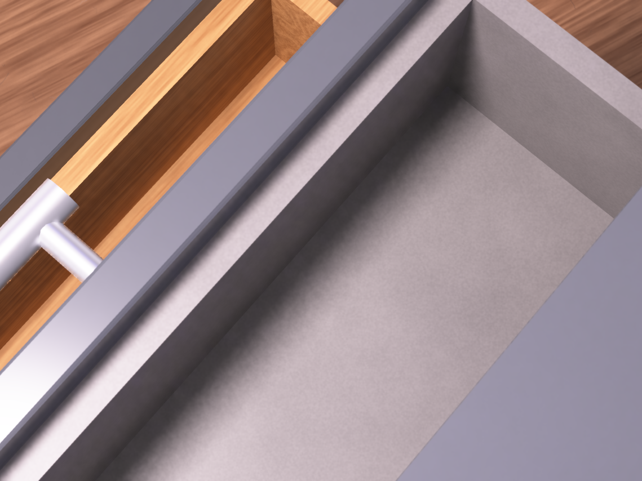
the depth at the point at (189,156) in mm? 441
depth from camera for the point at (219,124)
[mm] 444
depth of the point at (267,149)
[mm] 272
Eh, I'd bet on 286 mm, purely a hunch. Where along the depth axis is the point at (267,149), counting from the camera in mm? 272
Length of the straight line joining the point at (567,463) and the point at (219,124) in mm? 235
